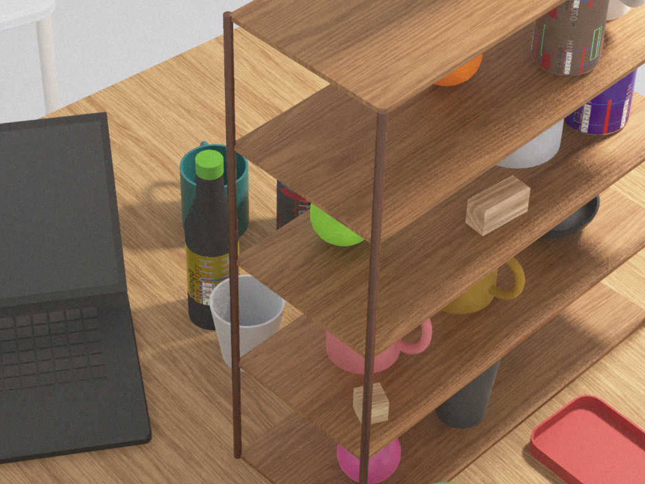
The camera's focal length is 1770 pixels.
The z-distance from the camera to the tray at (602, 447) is 190 cm.
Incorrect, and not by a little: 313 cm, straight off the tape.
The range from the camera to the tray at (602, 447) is 313 cm.
